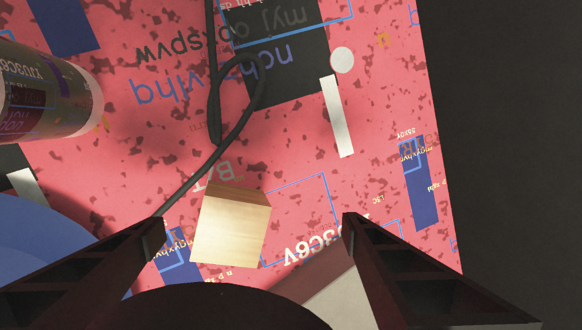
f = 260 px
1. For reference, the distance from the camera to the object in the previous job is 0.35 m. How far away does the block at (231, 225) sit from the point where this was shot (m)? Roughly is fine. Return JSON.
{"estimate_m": 0.16}
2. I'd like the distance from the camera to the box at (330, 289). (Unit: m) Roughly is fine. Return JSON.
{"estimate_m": 0.18}
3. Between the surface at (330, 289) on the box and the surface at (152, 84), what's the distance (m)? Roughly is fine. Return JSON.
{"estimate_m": 0.18}
